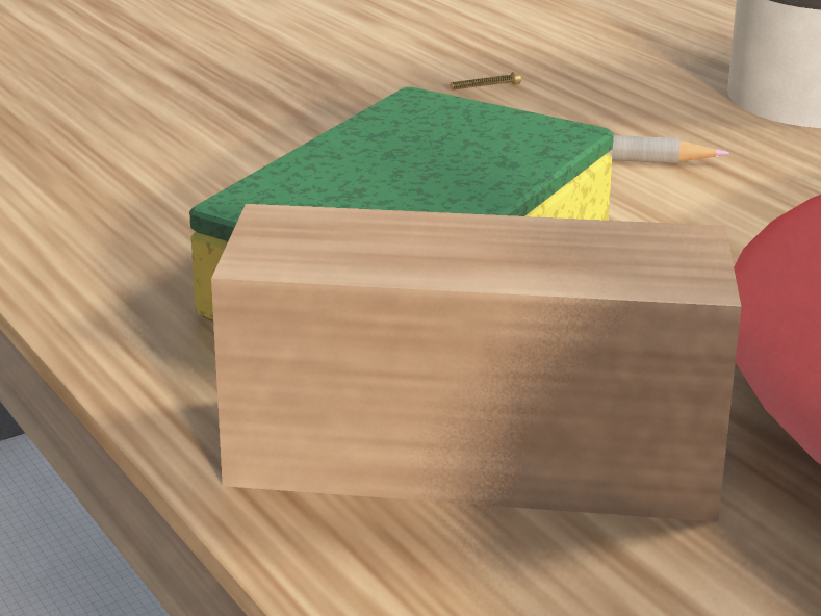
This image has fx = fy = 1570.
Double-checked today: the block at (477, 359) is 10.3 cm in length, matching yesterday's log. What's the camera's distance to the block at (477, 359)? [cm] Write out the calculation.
Physical size ≈ 10.3 cm (given)
Endpoints: (214, 337), (732, 374)
Size in the image = √((732 - 214)² + (374 - 337)²) = 519 px
Depth = focal length · physical size / size in the image = 1570 · 10.3 / 519 = 31.2 cm
